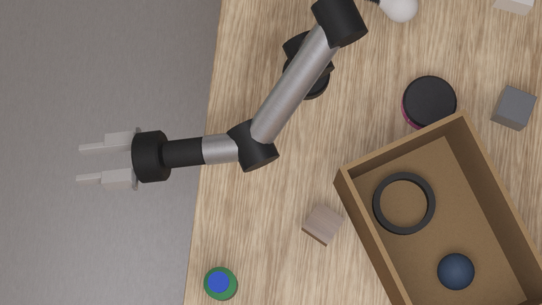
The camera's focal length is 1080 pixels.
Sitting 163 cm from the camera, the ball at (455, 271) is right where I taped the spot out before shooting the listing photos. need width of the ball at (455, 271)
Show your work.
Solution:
Depth = 163.0 cm (given)
Edge pixels: (437, 271), (474, 271)
Apparent size = 474 − 437 = 37 px
Actual size = depth × apparent size ÷ focal length = 163.0 × 37 ÷ 1080 = 5.6 cm
